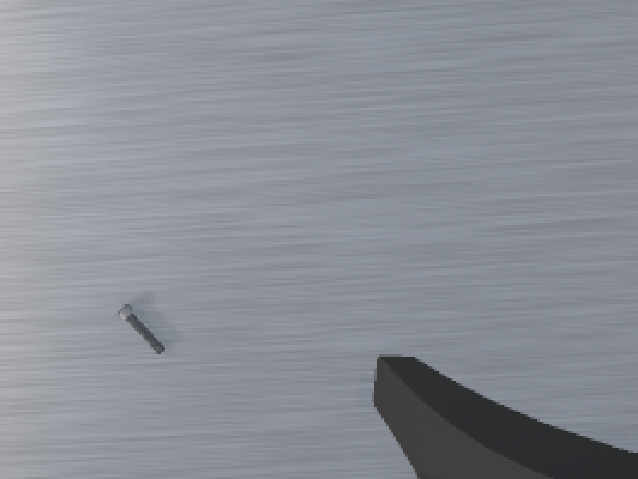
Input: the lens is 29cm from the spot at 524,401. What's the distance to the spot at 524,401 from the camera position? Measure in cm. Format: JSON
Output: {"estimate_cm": 29}
